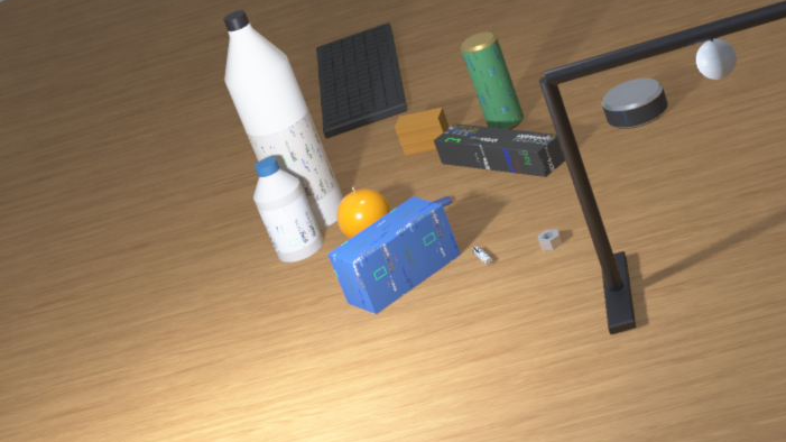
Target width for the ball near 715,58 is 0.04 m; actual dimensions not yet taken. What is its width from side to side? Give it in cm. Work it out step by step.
Distance: about 198.9 cm
Edges: (696, 59), (736, 59)
Size in pixels = 736 - 696 = 40 px
Focal length: about 1880 px
Actual size = distance * size in pixels / focal length = 198.9 * 40 / 1880 = 4.2 cm
